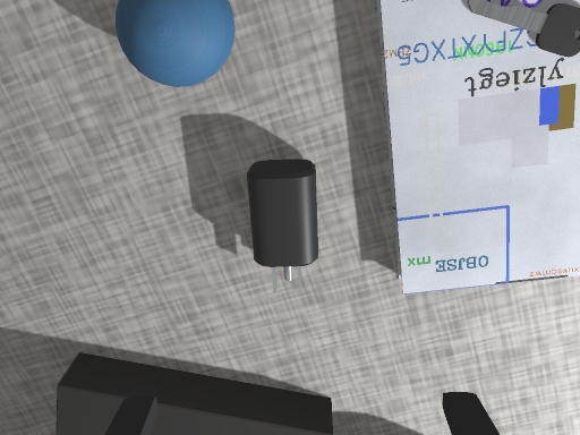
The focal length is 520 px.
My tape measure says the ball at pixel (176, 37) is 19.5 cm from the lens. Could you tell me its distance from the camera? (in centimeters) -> 19.5
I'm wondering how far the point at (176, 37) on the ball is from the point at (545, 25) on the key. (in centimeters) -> 14.8
